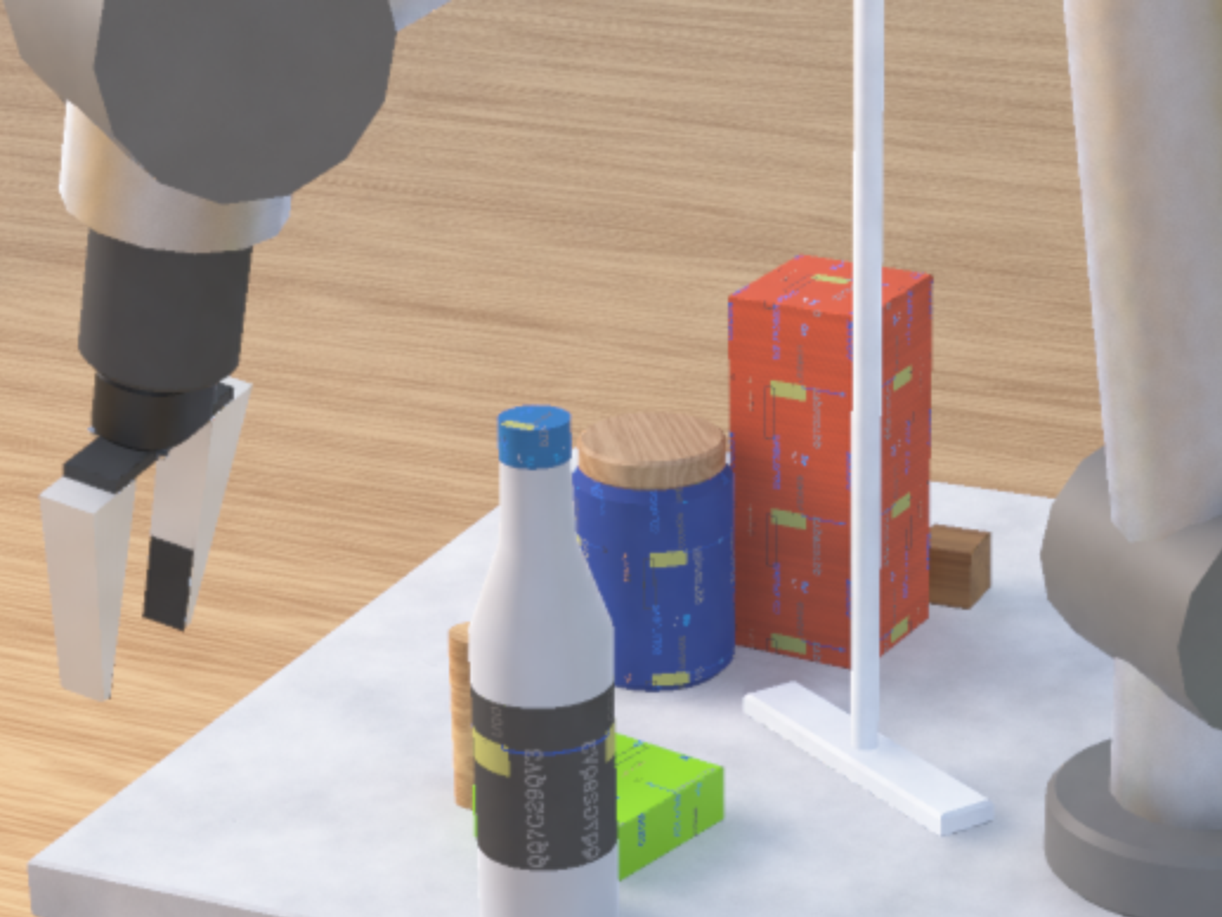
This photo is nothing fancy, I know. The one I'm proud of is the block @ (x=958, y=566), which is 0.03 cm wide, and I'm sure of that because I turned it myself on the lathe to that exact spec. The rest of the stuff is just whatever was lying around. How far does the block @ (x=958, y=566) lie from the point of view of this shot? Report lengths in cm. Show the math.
0.03 cm can't be right, so I'll go by the picture.
True size: about 3.2 cm
Opposite edges: (930, 567), (989, 567)
Apparent size = 989 - 930 = 59 px
Focal length: about 3590 px
Depth = focal length * true size / apparent size = 3590 * 3.2 / 59 = 194.7 cm
